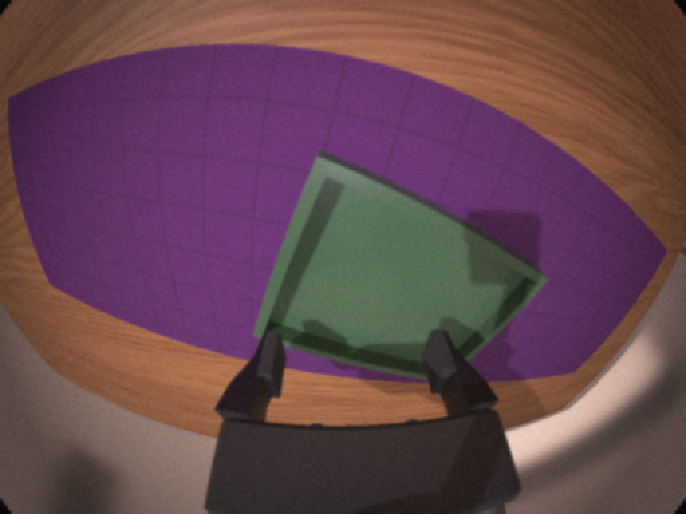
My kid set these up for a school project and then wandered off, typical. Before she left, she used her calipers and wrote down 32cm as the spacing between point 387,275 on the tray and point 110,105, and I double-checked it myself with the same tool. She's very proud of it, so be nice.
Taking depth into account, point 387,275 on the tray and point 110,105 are 32cm apart.
